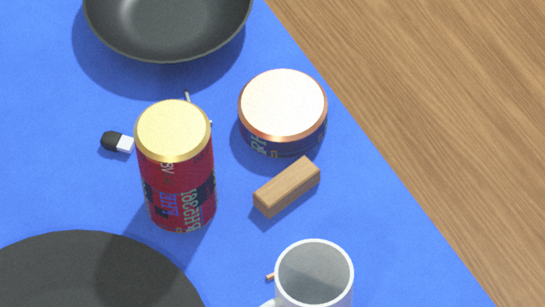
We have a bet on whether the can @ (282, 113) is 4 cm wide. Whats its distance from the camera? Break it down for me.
Physical size: about 8.4 cm
Edges: (237, 113), (327, 113)
Size in the image = 327 - 237 = 90 px
Focal length: about 1440 px
Depth = focal length * physical size / size in the image = 1440 * 8.4 / 90 = 134.4 cm
